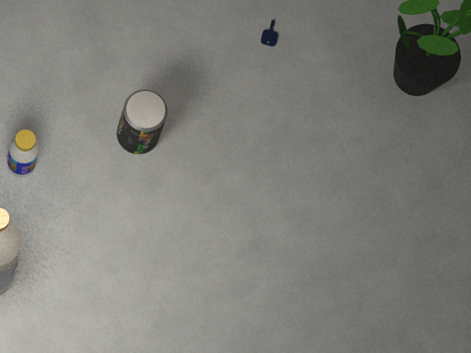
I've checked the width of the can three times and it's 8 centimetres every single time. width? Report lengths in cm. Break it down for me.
Physical size ≈ 8.0 cm (from the question)
Answer: 8.0 cm
